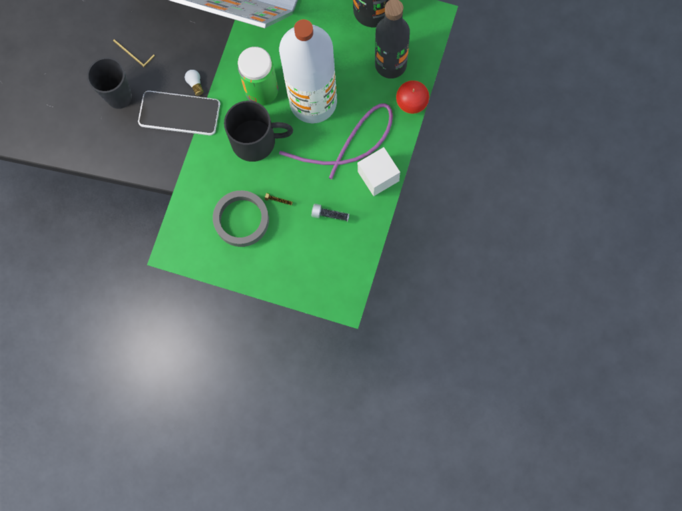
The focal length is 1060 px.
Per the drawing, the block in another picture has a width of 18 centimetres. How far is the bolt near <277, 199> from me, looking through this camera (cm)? 191 cm
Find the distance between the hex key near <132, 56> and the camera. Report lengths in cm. 199 cm
